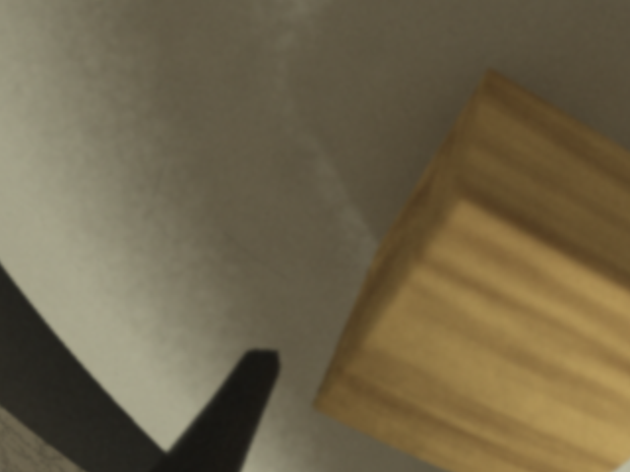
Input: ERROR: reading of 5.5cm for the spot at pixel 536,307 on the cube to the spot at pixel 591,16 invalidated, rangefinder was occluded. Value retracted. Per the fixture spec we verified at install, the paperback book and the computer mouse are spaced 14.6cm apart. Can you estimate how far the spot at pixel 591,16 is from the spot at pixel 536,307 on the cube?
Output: 4.9cm.
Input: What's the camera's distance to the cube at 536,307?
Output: 6.3cm.
